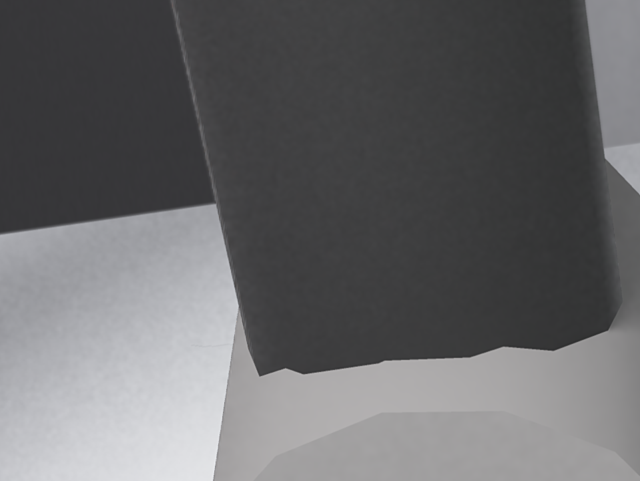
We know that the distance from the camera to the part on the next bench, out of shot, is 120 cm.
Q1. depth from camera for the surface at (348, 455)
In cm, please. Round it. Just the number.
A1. 48

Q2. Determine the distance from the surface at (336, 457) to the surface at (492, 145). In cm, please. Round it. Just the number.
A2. 7

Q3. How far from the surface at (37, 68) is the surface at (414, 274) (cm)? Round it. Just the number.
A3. 179

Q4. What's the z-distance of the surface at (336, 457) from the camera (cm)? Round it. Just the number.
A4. 48

